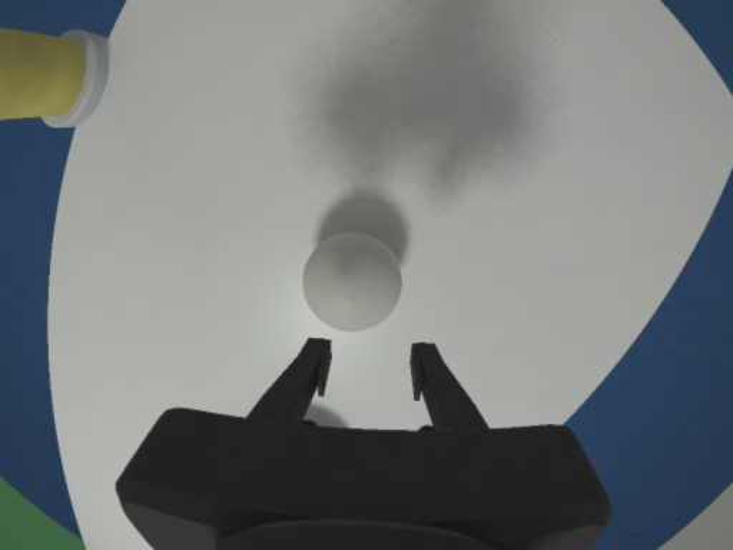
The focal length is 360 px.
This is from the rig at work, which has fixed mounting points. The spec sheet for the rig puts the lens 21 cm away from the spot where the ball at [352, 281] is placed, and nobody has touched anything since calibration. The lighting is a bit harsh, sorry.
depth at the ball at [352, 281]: 21 cm
